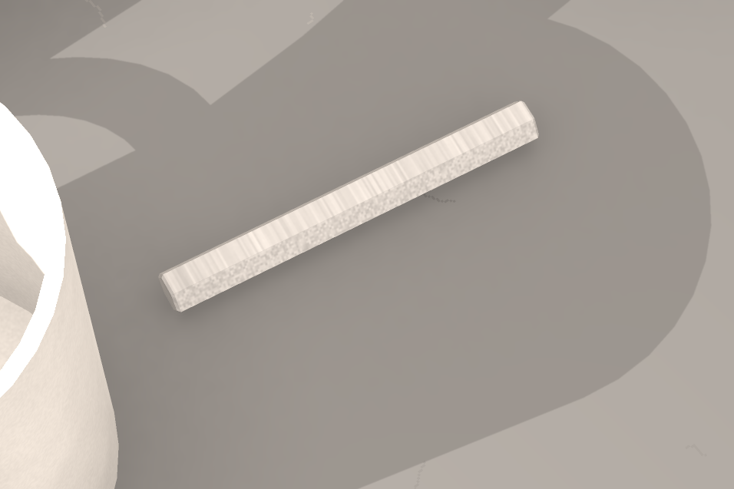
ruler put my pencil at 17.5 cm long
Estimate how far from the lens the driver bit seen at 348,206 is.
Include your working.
True size ≈ 8.0 cm
Edge pixels: (165, 295), (532, 117)
Size in pixels = √((532 − 165)² + (295 − 117)²) = 408 px
Focal length ≈ 2810 px
Depth = focal length × true size ÷ size in pixels = 2810 × 8.0 ÷ 408 = 55.1 cm
